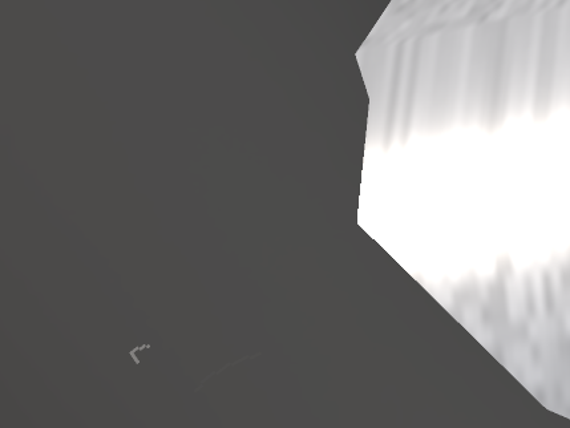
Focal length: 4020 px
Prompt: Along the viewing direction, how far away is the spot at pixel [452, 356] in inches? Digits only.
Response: 10.9

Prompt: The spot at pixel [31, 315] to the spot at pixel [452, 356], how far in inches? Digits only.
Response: 1.2

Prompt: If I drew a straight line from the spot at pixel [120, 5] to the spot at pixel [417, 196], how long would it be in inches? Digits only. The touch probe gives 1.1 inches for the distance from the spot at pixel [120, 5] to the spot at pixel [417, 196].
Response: 1.1

